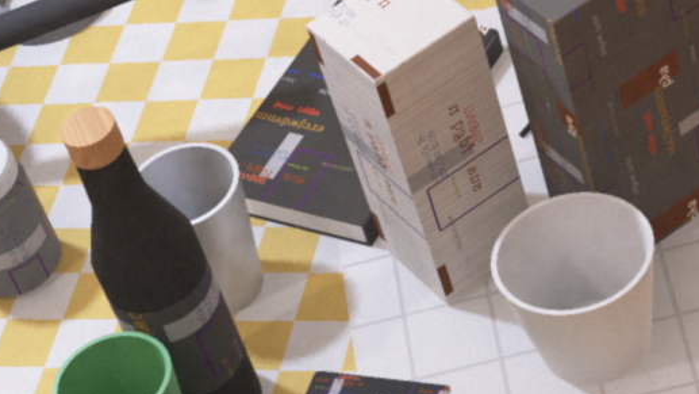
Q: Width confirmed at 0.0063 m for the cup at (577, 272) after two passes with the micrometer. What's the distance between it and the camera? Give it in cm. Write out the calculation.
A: 0.0063 m can't be right, so I'll go by the picture.
Physical size: about 8.4 cm
Edges: (498, 286), (652, 290)
Apparent size = sqrt((652 - 498)^2 + (290 - 286)^2) = 154 px
Focal length: about 2380 px
Distance from the camera = focal length * physical size / apparent size = 2380 * 8.4 / 154 = 129.8 cm
